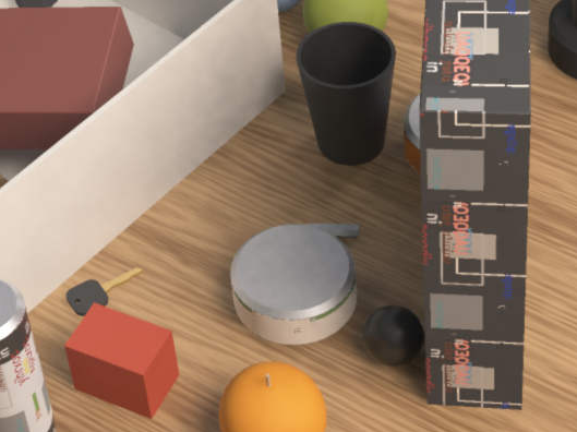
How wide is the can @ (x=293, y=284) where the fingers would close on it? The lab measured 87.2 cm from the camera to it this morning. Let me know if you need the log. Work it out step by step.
Depth = 87.2 cm (from the question)
Opposite edges: (233, 290), (355, 278)
Apparent span = √((355 - 233)² + (290 - 278)²) = 123 px
Focal length ≈ 1740 px
Real span = depth · apparent span / focal length = 87.2 · 123 / 1740 = 6.2 cm
